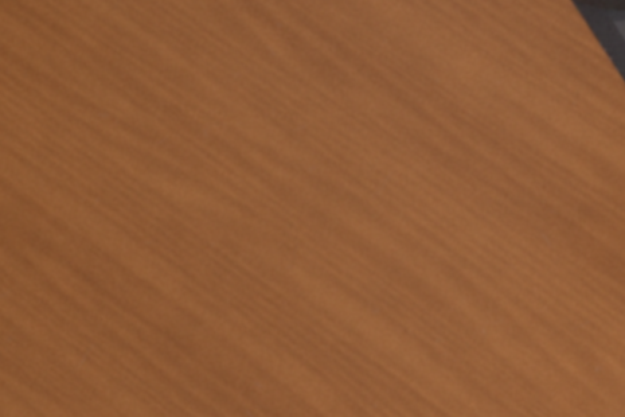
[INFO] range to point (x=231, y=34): 2.63 m
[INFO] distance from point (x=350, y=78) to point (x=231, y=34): 0.07 m
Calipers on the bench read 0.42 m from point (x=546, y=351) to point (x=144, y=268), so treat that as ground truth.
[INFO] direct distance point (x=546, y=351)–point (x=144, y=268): 0.42 m
